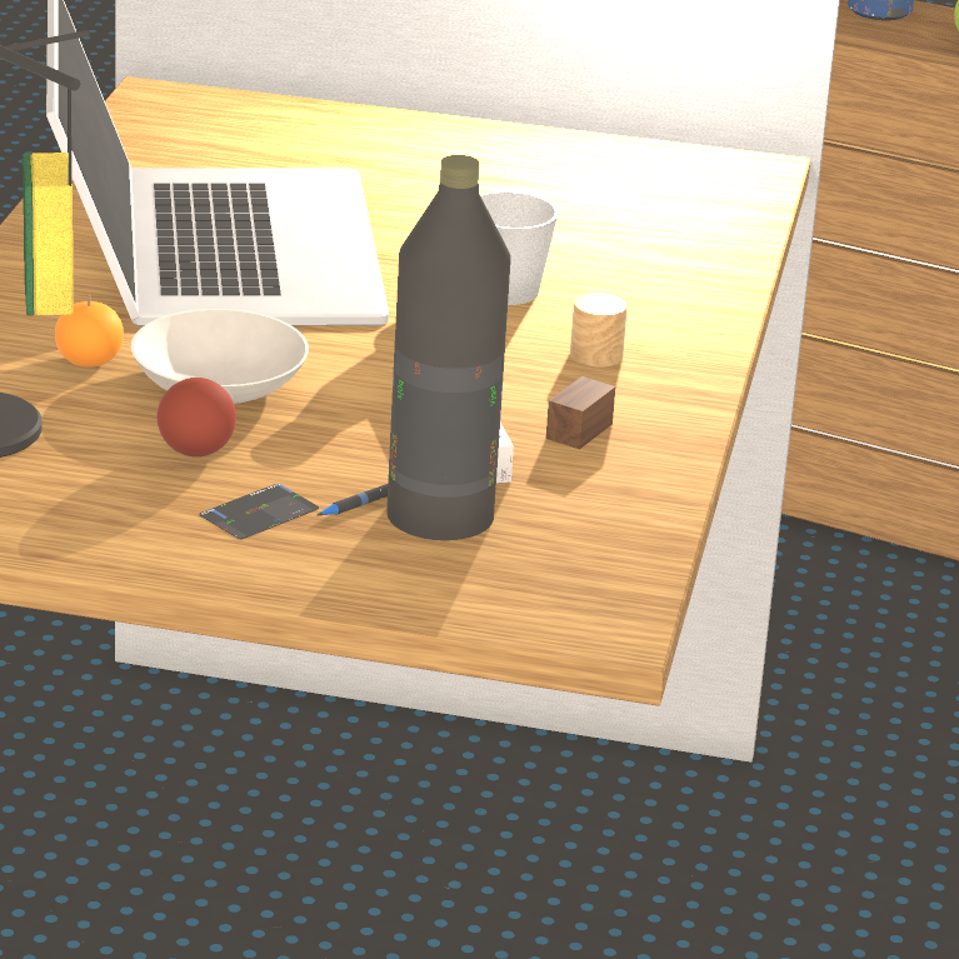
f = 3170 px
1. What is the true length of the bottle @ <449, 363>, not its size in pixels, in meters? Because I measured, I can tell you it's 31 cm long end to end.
From what you told me, 0.31 meters.
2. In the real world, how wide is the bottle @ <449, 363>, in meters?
0.08 meters
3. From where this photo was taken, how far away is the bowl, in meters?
The camera is 2.75 meters from the bowl.
